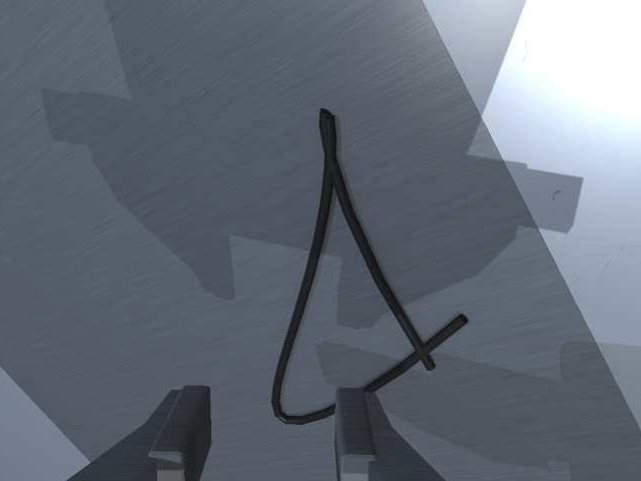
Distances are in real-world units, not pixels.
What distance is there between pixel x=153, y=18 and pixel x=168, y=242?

about 0.075 metres

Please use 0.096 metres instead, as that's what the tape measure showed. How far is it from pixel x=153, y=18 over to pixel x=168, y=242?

0.096 metres

